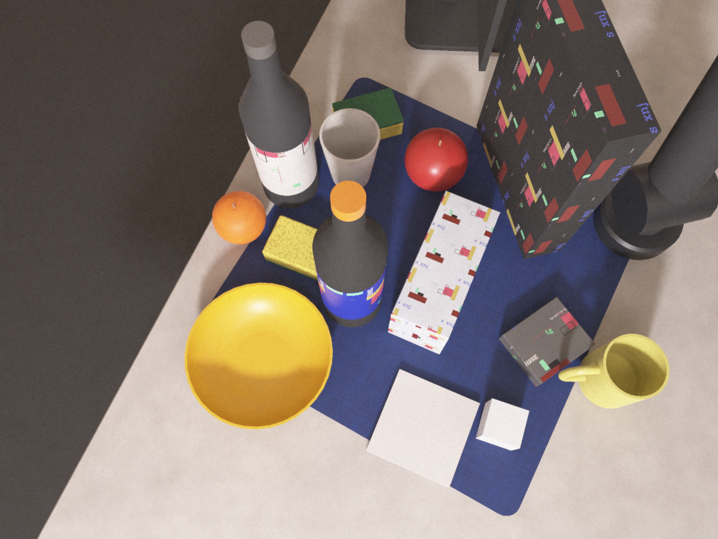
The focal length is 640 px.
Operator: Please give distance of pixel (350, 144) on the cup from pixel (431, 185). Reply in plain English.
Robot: The straight-line distance between pixel (350, 144) on the cup and pixel (431, 185) is 123 mm.
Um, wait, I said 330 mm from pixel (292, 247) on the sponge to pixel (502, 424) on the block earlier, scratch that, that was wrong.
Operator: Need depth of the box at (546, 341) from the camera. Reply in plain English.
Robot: Seen from the camera, the box at (546, 341) lies at a depth of 773 mm.
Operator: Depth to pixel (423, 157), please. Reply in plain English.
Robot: Along the camera's viewing axis, pixel (423, 157) is 803 mm out.
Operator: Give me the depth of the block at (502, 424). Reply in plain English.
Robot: Relative to the camera, the block at (502, 424) sits at a depth of 723 mm.
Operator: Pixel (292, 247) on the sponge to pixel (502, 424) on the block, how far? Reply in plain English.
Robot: From pixel (292, 247) on the sponge to pixel (502, 424) on the block it is 331 mm.
